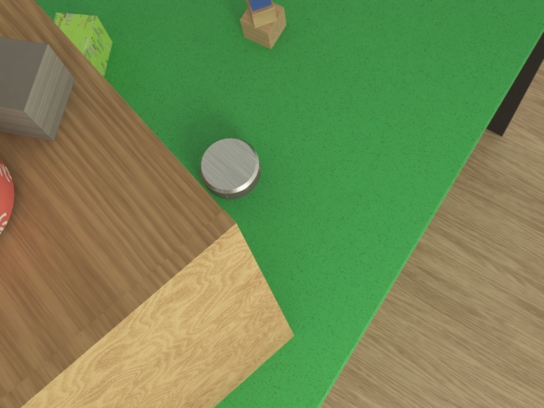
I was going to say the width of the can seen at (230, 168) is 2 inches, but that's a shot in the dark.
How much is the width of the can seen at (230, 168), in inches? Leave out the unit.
3

